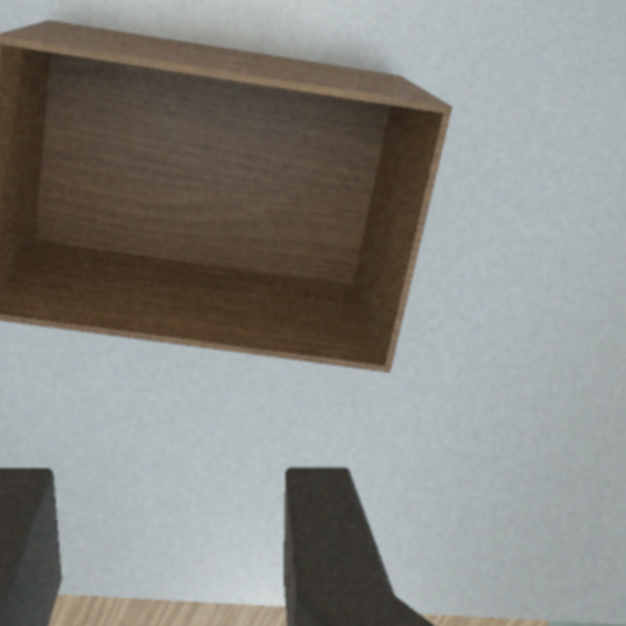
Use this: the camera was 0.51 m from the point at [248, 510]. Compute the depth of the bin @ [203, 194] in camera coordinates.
around 0.43 m
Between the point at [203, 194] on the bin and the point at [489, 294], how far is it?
around 0.166 m
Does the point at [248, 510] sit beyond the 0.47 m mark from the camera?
yes
